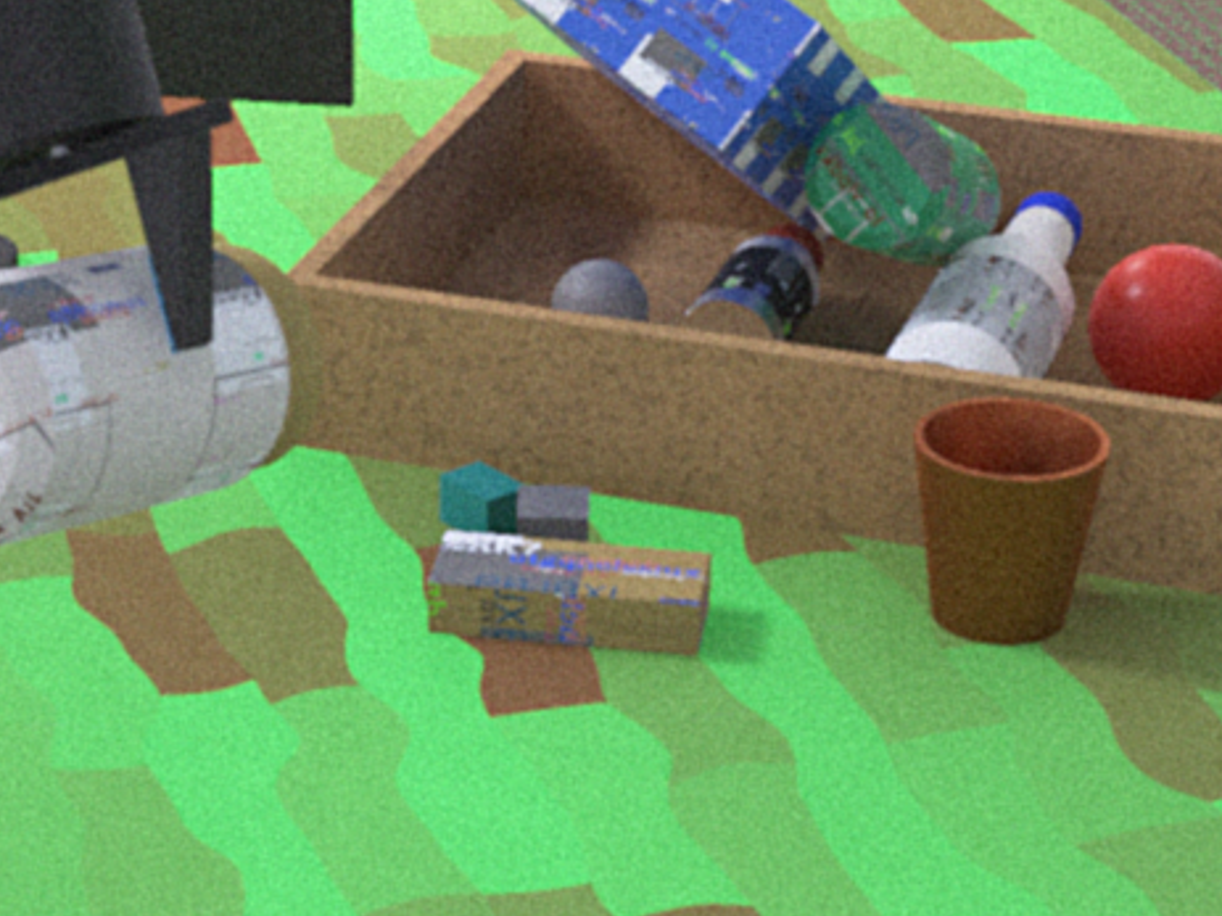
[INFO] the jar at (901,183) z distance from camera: 164 cm
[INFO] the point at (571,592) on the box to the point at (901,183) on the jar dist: 25 cm
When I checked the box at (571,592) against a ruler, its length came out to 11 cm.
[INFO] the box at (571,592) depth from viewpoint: 158 cm
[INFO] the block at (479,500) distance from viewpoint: 166 cm
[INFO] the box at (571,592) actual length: 11 cm
